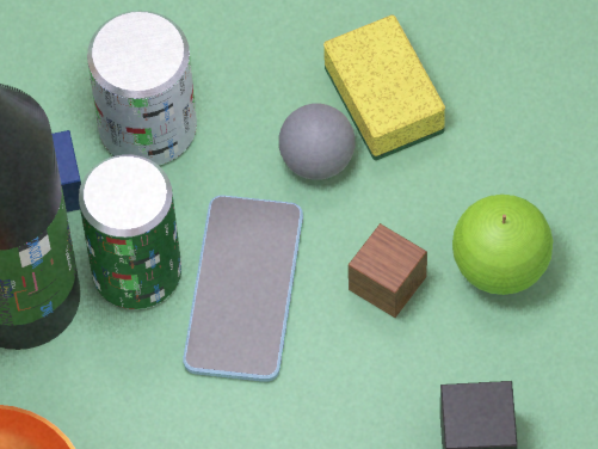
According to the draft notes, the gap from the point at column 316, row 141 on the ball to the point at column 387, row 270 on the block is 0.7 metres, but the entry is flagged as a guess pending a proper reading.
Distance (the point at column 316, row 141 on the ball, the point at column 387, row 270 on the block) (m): 0.1
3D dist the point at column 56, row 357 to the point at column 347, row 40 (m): 0.3
